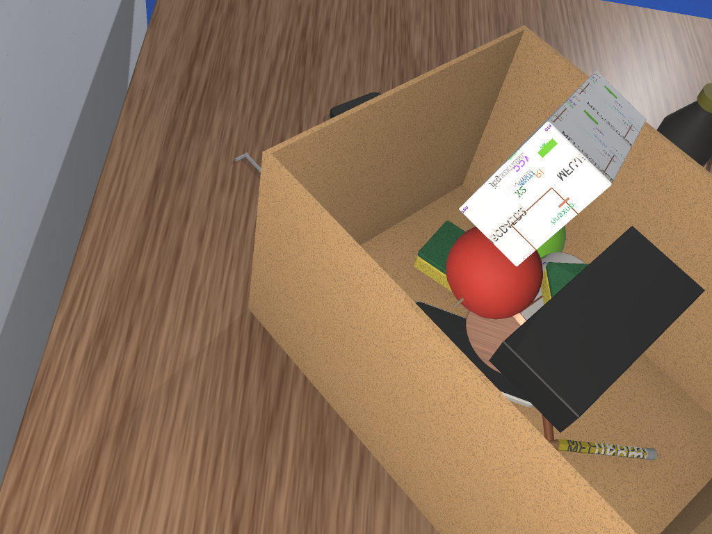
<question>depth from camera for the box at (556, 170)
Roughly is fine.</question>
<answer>The z-distance from the camera to the box at (556, 170) is 21 inches.</answer>
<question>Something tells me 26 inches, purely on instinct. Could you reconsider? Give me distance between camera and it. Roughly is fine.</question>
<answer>Relative to the camera, the box at (556, 170) sits at a depth of 21 inches.</answer>
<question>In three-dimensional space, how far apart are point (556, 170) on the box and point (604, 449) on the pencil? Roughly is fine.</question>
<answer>Measured point to point, point (556, 170) on the box and point (604, 449) on the pencil are 12 inches apart.</answer>
